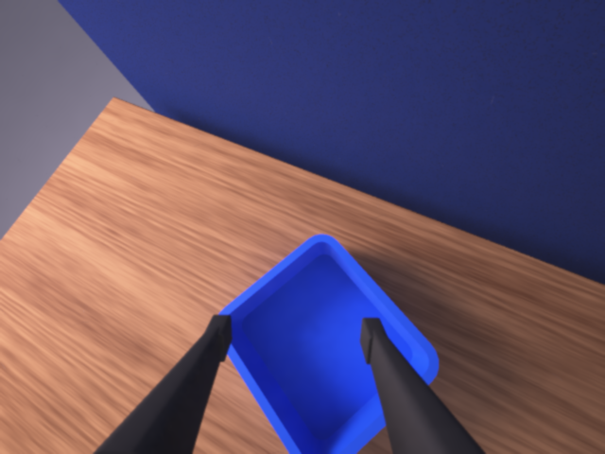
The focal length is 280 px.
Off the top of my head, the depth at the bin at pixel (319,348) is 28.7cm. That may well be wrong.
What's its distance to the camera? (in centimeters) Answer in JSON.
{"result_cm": 29.5}
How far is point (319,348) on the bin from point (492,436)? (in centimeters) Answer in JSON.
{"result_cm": 17.3}
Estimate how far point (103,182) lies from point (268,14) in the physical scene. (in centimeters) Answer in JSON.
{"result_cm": 32.5}
